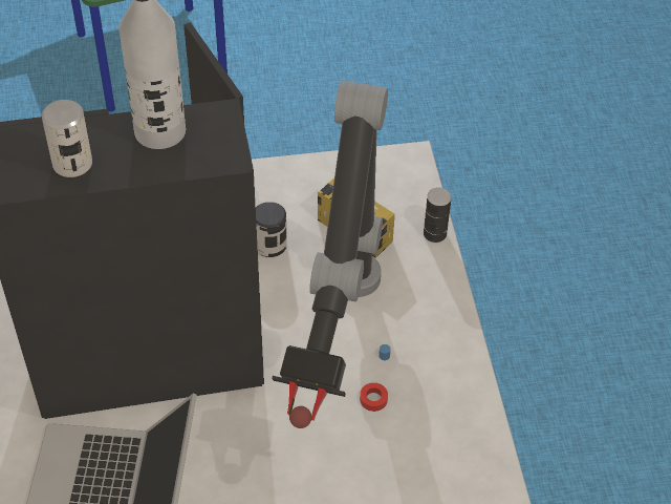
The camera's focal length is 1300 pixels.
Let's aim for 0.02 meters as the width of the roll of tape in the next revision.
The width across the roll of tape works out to 0.06 meters.
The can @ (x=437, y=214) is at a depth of 2.84 meters.
